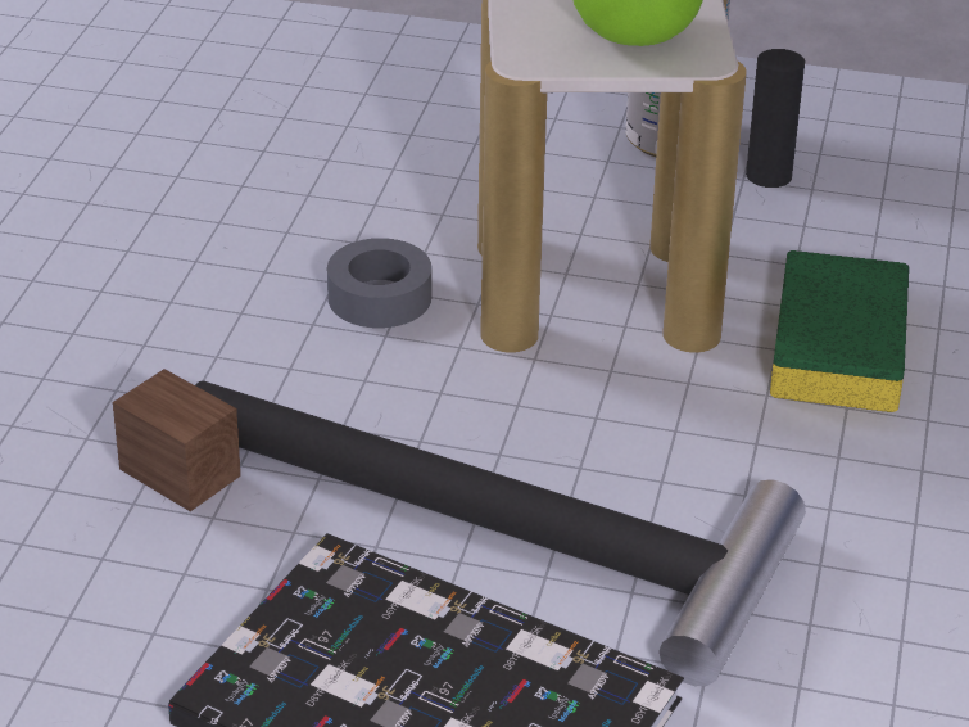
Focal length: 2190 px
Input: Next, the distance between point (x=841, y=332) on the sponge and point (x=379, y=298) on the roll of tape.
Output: Approx. 0.229 metres.
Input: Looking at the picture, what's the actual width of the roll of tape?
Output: Approx. 0.052 metres.
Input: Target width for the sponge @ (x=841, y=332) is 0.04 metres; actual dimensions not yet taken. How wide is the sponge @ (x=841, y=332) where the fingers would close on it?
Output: Approx. 0.061 metres.
